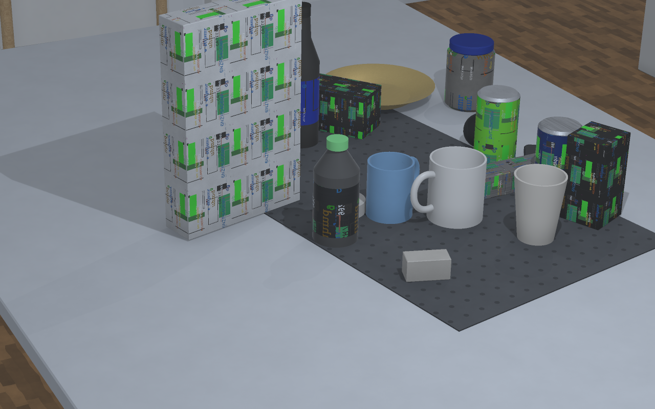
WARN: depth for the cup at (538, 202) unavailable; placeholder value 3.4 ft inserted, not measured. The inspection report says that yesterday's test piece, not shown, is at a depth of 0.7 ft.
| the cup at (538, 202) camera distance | 6.6 ft |
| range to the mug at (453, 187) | 6.7 ft |
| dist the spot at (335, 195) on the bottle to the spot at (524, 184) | 0.9 ft |
